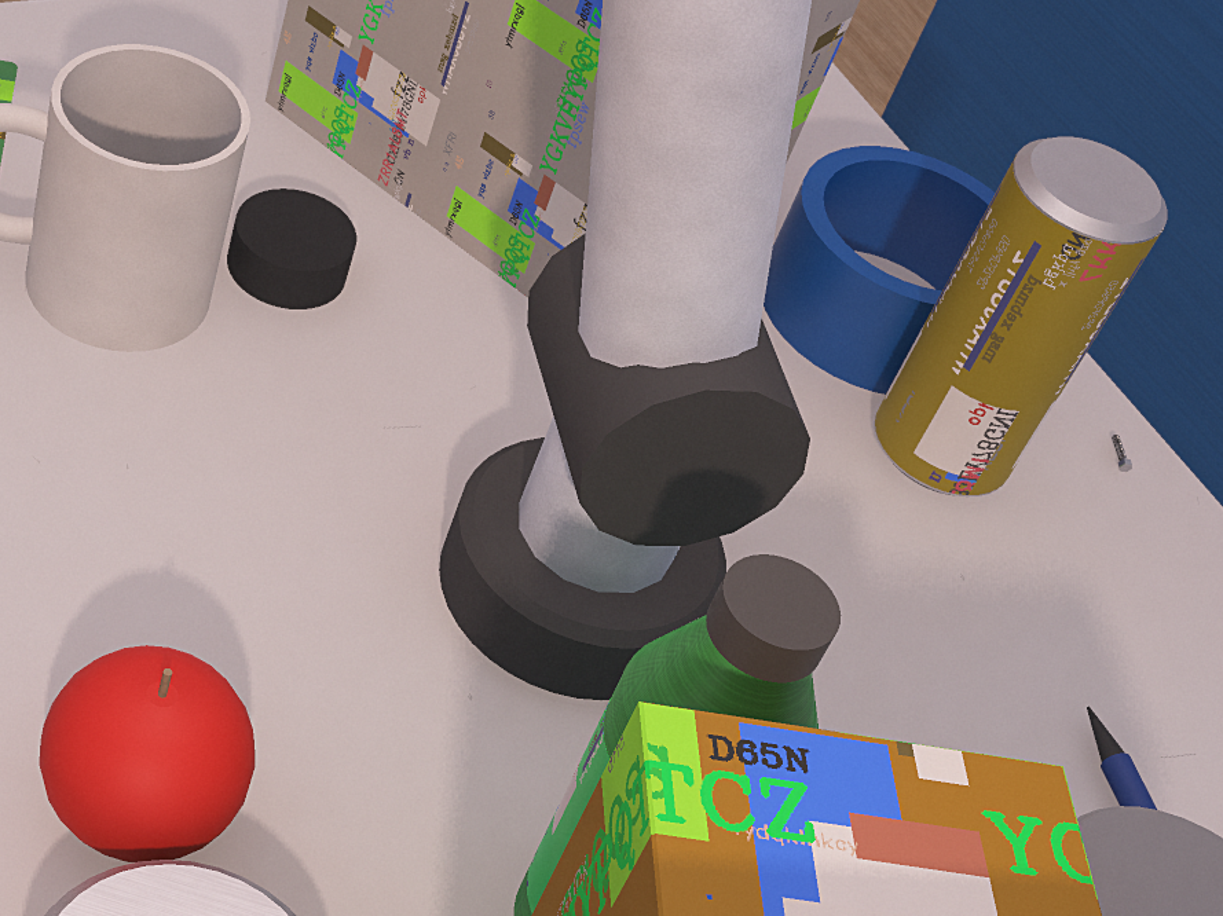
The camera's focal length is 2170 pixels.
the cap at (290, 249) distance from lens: 79.8 cm
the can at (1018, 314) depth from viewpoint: 73.7 cm
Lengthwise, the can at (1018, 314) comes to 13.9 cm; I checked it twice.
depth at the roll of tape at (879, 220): 88.4 cm
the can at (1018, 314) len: 13.9 cm
